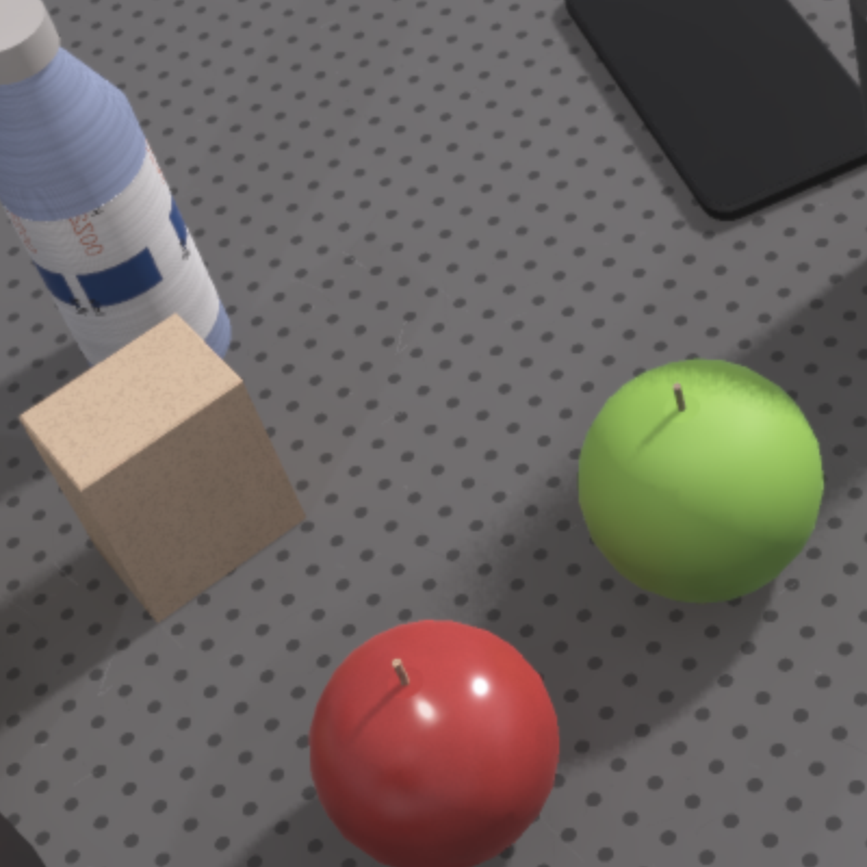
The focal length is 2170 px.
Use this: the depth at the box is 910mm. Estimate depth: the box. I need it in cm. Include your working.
Distance from the camera = 91.0 cm (given)
So the depth is 91.0 cm.
